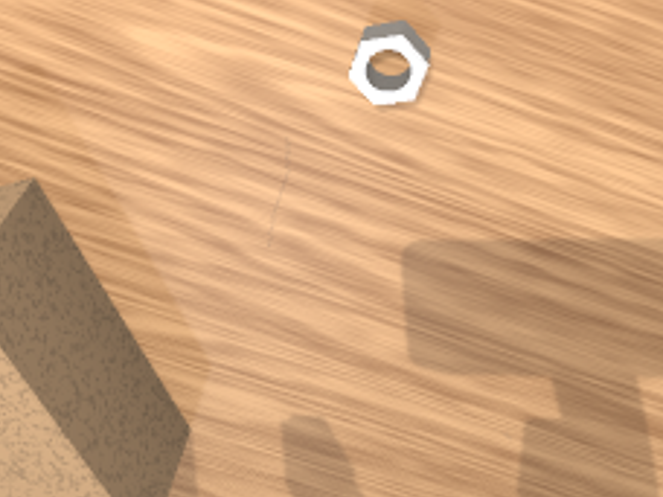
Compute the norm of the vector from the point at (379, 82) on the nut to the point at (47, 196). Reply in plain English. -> About 4 inches apart.
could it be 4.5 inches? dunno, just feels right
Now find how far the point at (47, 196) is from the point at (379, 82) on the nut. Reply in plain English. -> Roughly 4 inches.
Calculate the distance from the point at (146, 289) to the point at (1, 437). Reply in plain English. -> About 2.3 inches.
